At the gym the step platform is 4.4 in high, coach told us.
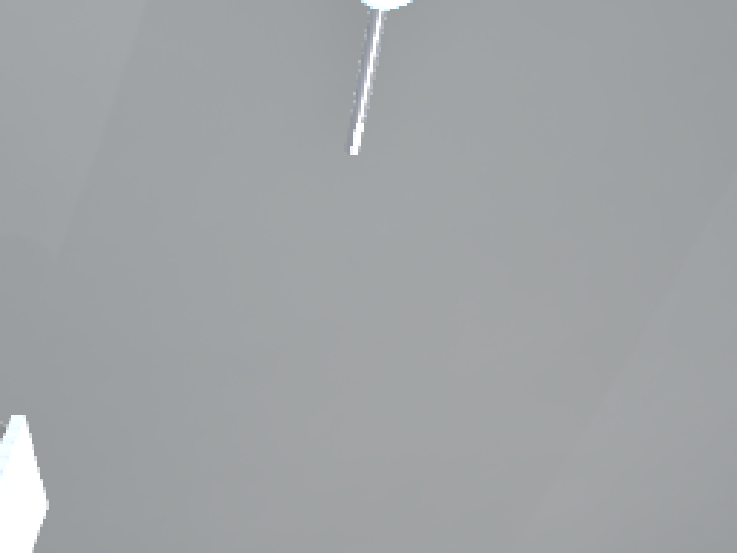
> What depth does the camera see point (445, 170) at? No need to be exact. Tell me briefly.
About 11 in.
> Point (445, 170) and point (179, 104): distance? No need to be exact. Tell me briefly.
Looks like 3 in.
